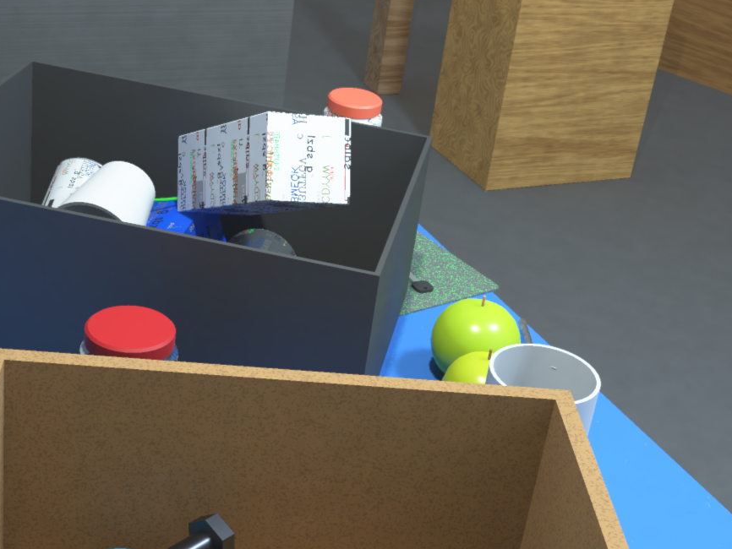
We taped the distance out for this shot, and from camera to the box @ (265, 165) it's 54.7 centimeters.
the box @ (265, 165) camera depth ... 54.7 centimeters
